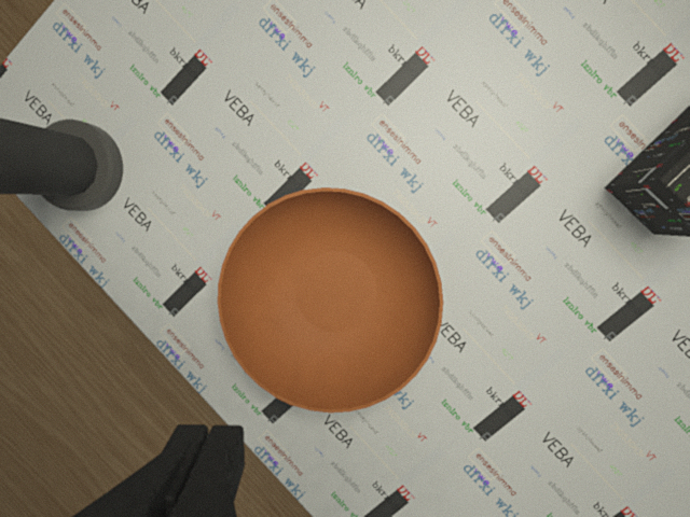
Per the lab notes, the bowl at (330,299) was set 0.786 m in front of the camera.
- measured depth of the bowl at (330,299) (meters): 0.786
